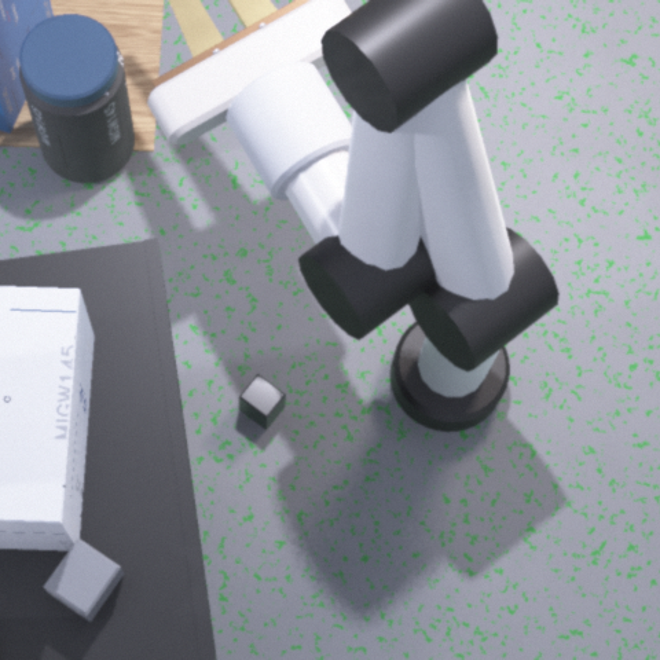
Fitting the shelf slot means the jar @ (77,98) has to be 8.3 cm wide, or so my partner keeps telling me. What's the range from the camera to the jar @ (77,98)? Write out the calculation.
Physical size ≈ 7.0 cm
Edge pixels: (30, 112), (125, 84)
Apparent size = √((125 - 30)² + (112 - 84)²) = 99 px
Focal length ≈ 1430 px
Depth = focal length · physical size / apparent size = 1430 · 7.0 / 99 = 101.1 cm
